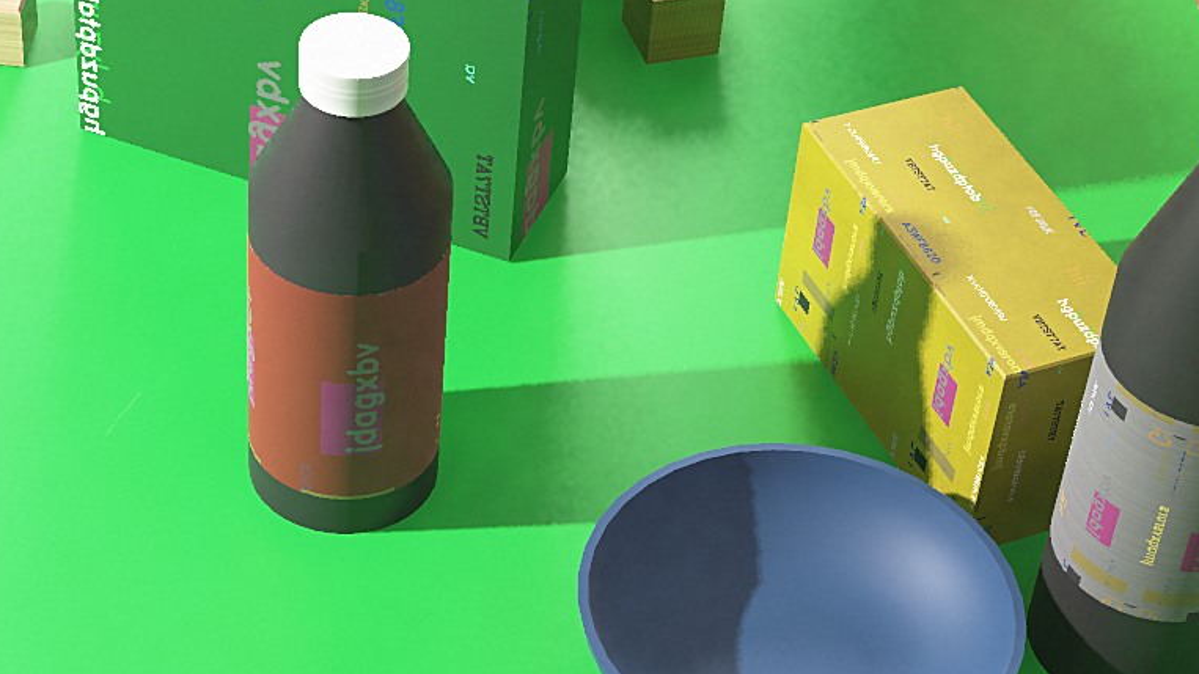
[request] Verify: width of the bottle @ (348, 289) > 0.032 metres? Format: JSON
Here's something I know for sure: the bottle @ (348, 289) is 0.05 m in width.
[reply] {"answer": true}
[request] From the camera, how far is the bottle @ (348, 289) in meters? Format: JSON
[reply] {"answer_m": 0.731}
